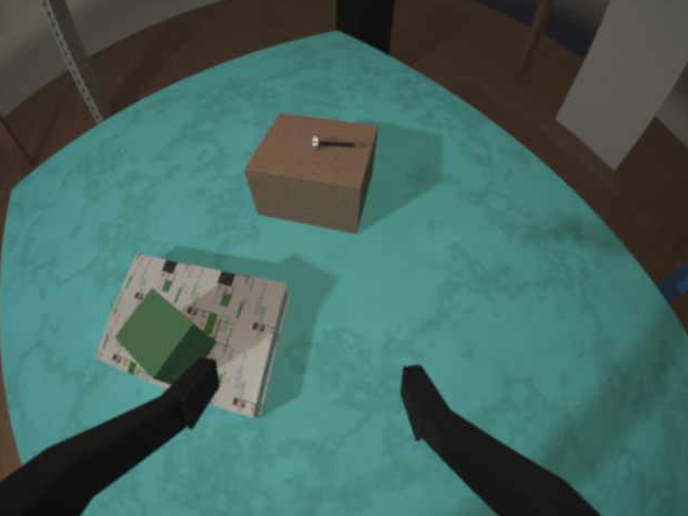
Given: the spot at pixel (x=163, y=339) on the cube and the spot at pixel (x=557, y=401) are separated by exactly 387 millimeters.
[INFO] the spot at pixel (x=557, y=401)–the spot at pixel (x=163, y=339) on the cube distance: 387 millimeters
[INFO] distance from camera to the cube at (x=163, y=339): 212 millimeters
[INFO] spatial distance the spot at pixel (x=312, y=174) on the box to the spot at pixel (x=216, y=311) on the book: 163 millimeters
